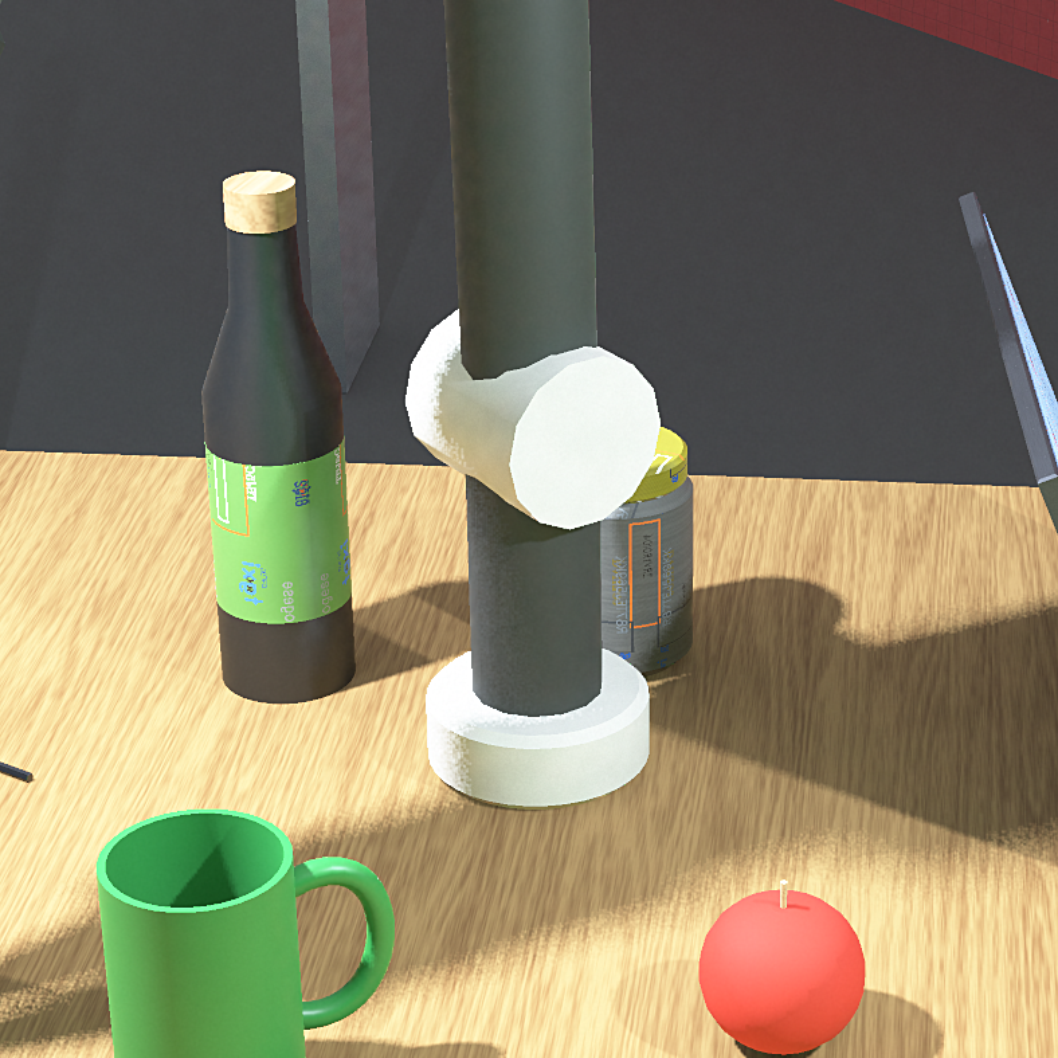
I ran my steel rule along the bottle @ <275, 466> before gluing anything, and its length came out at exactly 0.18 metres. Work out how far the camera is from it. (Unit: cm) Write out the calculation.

Actual size ≈ 18.0 cm (as stated)
Endpoints: (259, 171), (289, 702)
Size in pixels = √((289 - 259)² + (702 - 171)²) = 532 px
Focal length ≈ 2930 px
Distance = focal length × actual size / size in pixels = 2930 × 18.0 / 532 = 99.1 cm
